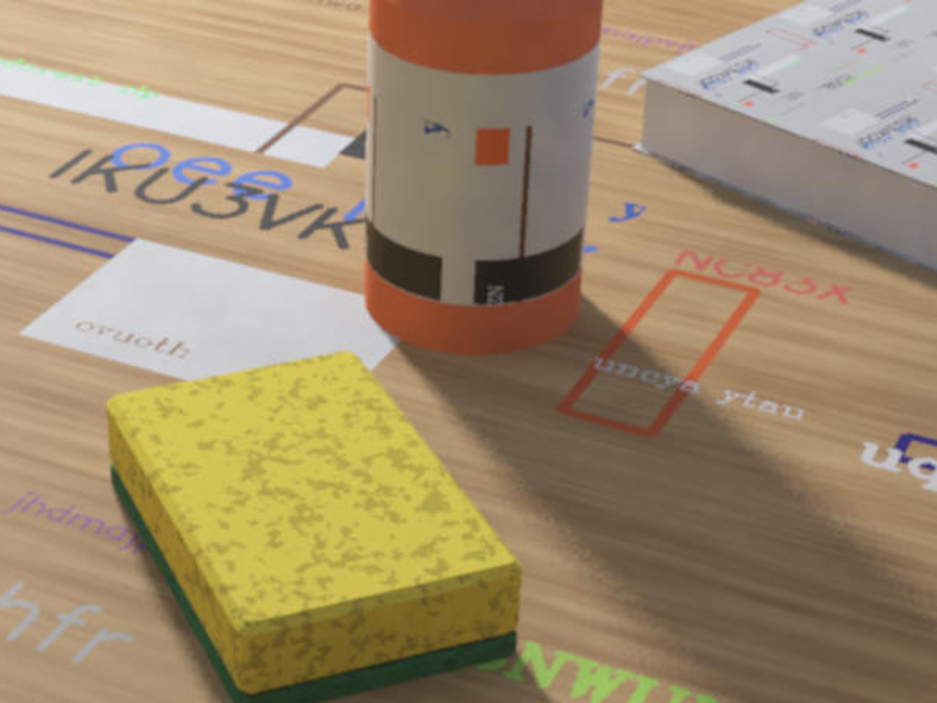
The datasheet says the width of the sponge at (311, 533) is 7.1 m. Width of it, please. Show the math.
7.1 m can't be right, so I'll go by the picture.
Depth ≈ 50.3 cm
Edge pixels: (157, 563), (460, 490)
Span in pixels = √((460 − 157)² + (563 − 490)²) = 312 px
Focal length ≈ 2240 px
True span = depth × span in pixels ÷ focal length = 50.3 × 312 ÷ 2240 = 7.0 cm
